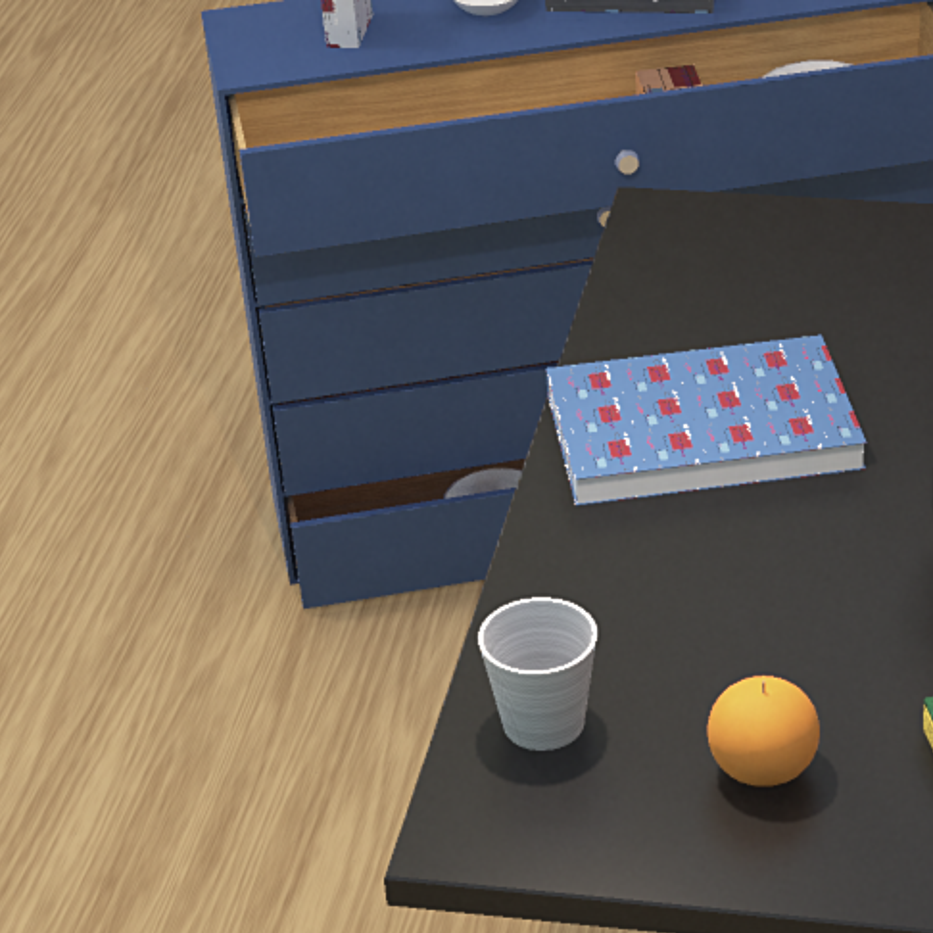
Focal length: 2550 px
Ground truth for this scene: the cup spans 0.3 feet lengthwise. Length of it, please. 0.3 feet end to end.
